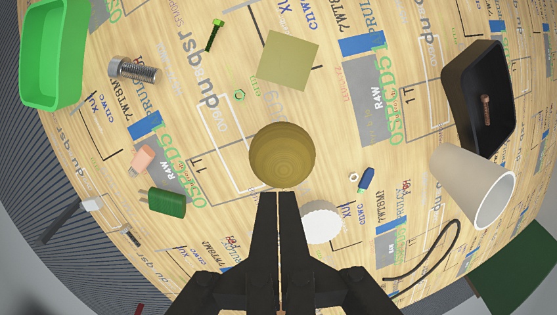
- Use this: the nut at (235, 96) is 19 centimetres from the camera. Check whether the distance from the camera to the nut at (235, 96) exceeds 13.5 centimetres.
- yes
